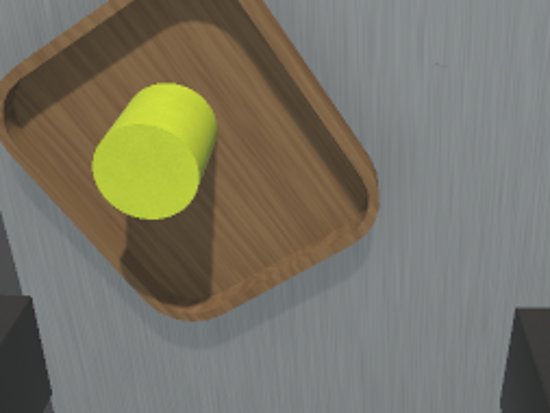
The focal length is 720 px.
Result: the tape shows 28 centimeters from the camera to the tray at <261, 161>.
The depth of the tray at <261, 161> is 28 centimeters.
